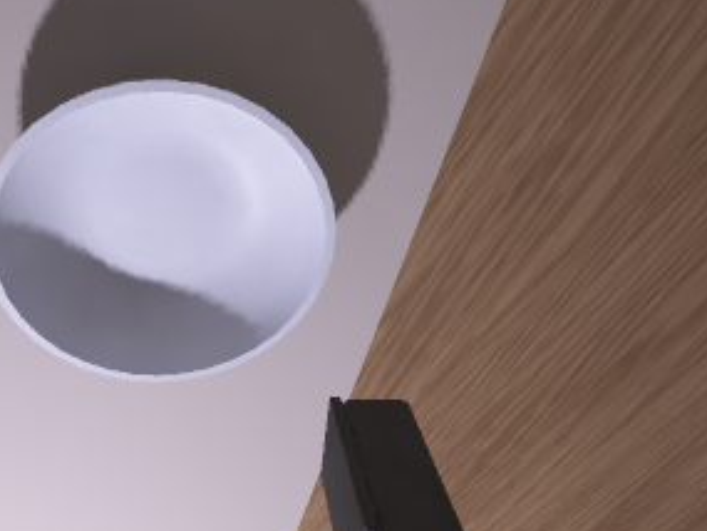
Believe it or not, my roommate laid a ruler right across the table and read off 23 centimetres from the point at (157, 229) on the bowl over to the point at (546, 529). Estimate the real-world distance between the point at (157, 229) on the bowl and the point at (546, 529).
No need to estimate: it's 23 centimetres.
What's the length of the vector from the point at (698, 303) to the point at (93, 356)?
It comes to 19.8 centimetres.
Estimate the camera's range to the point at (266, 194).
20.1 centimetres.
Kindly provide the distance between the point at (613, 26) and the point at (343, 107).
Straight line: 6.8 centimetres.
